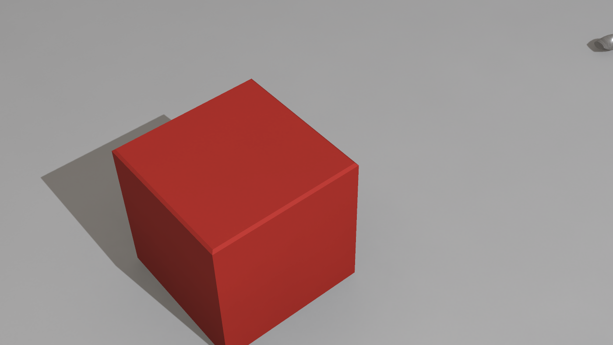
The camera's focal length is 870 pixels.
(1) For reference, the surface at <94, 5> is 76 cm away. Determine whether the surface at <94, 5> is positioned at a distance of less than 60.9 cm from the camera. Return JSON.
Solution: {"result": false}
